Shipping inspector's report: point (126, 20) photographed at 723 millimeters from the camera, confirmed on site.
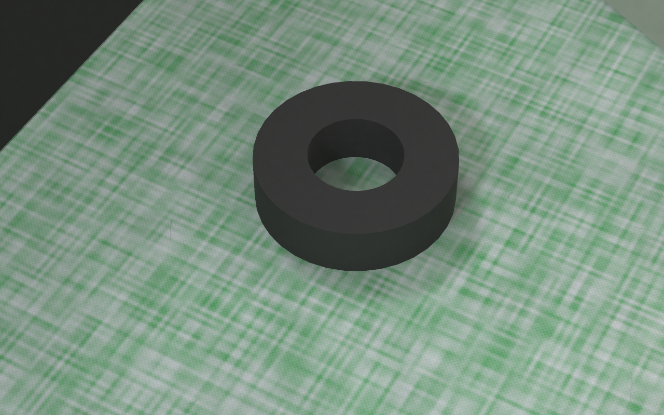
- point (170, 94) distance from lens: 692 millimeters
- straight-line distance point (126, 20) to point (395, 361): 224 millimeters
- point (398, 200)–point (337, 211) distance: 25 millimeters
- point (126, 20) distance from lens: 723 millimeters
